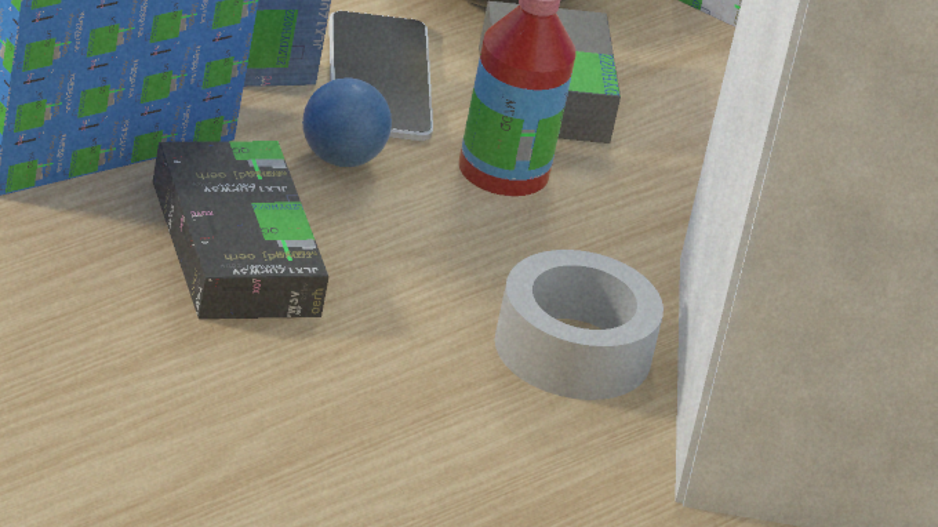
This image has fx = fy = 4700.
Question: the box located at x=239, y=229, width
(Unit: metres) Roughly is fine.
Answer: About 0.1 m.

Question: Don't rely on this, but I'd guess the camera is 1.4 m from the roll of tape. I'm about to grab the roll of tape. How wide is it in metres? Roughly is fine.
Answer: About 0.1 m.

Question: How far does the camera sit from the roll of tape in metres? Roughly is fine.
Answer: About 3.3 m.

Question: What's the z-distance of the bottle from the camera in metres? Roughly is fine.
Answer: About 3.5 m.

